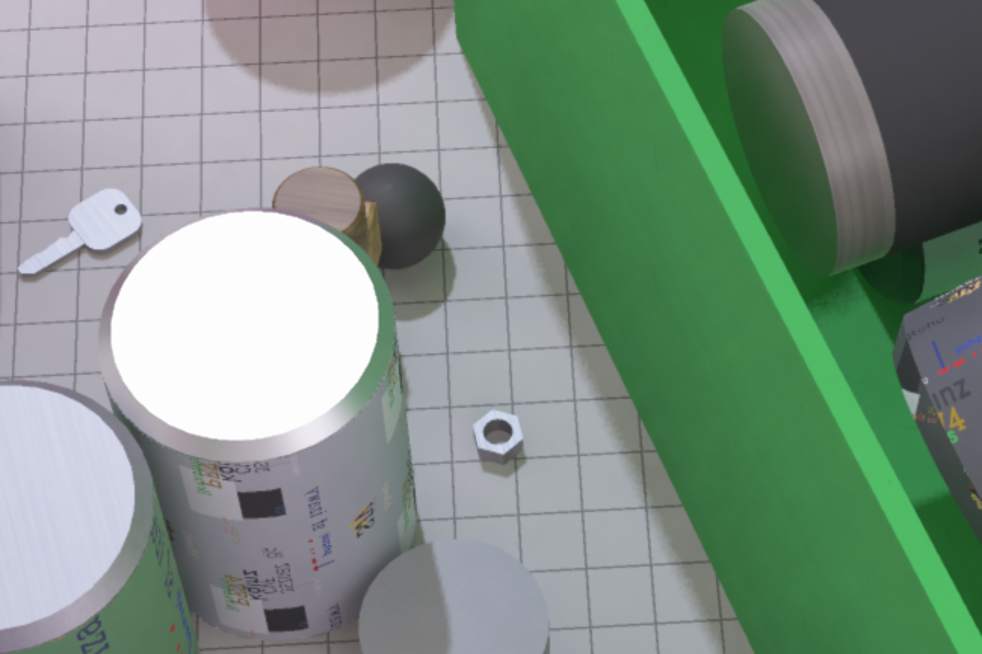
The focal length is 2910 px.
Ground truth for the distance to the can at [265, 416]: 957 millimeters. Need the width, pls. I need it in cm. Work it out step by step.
Distance = 95.7 cm (given)
Edge pixels: (144, 454), (401, 390)
Size in pixels = √((401 - 144)² + (454 - 390)²) = 265 px
Physical size = distance · size in pixels / focal length = 95.7 · 265 / 2910 = 8.7 cm
